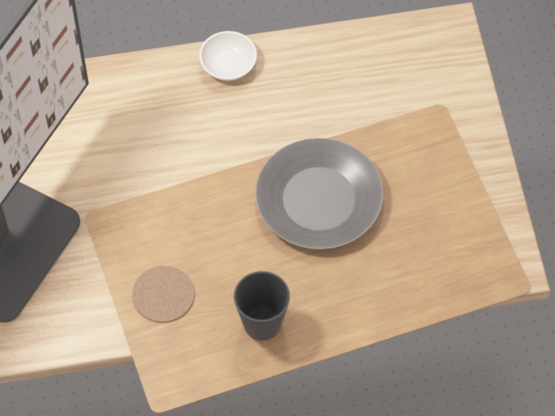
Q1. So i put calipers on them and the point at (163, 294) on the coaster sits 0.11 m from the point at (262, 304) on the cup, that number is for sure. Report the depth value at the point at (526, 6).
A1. 2.92 m

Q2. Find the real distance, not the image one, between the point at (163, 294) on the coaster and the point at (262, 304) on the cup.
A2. 0.11 m

